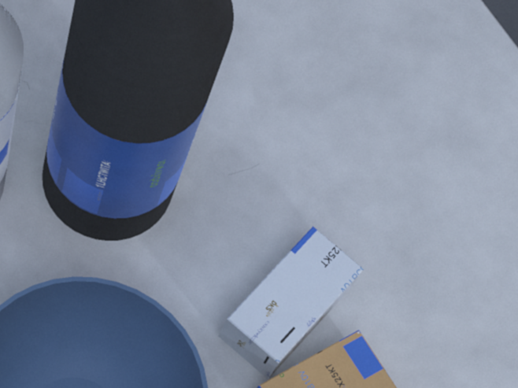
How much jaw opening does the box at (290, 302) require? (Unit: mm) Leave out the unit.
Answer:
44
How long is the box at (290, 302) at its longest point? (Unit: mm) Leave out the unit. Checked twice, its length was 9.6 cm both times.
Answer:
96
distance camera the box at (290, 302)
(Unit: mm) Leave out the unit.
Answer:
1232
